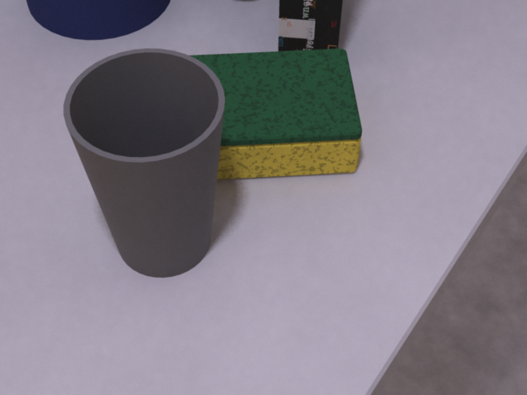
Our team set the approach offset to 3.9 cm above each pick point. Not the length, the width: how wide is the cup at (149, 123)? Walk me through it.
Distance from the camera ≈ 41.0 cm
Edge pixels: (92, 187), (221, 133)
Size in pixels = √((221 - 92)² + (187 - 133)²) = 140 px
Focal length ≈ 850 px
Physical size = distance from the camera · size in pixels / focal length = 41.0 · 140 / 850 = 6.8 cm
